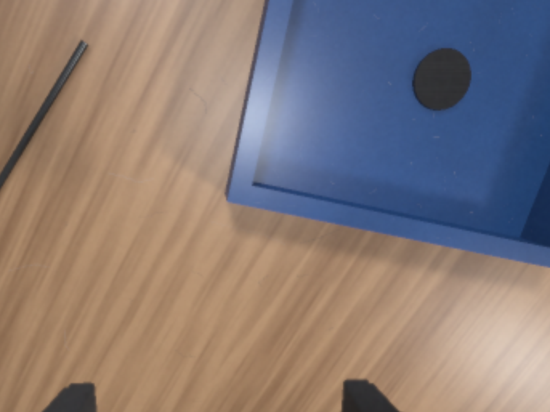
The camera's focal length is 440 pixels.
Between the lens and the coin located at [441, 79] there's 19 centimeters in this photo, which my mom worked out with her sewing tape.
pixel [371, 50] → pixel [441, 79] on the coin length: 3 centimeters.
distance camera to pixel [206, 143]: 18.4 centimeters.
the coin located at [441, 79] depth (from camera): 19 centimeters.
